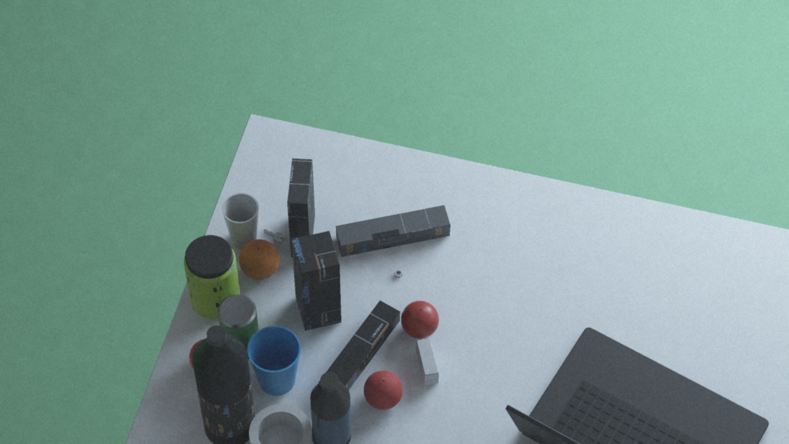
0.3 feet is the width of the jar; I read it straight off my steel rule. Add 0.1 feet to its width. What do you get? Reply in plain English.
That comes to 0.4 feet.

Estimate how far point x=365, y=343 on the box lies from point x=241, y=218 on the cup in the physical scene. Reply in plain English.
It comes to 1.2 feet.

